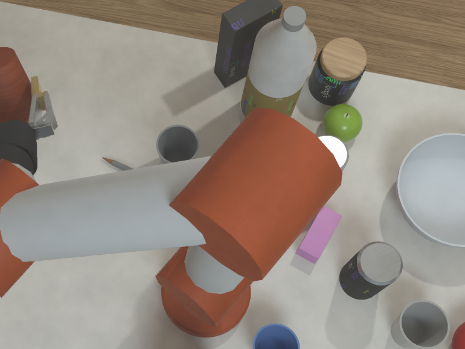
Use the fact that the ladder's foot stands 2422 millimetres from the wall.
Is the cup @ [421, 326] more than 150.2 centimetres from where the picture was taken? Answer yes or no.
no

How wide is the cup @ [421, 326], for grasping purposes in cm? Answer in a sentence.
The span of the cup @ [421, 326] from edge to edge is 8.1 centimetres.

